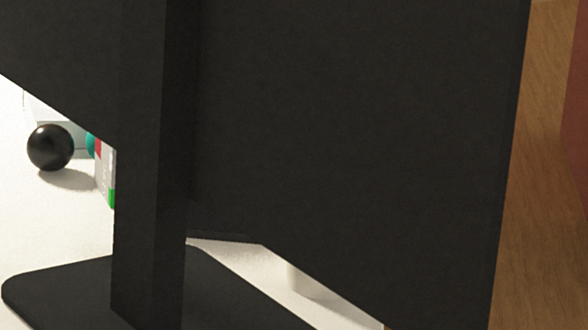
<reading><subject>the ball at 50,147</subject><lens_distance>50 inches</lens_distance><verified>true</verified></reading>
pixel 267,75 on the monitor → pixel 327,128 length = 2.5 inches
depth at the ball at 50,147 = 50 inches
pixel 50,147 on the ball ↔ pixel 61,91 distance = 6.9 inches
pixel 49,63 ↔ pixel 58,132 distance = 6.8 inches
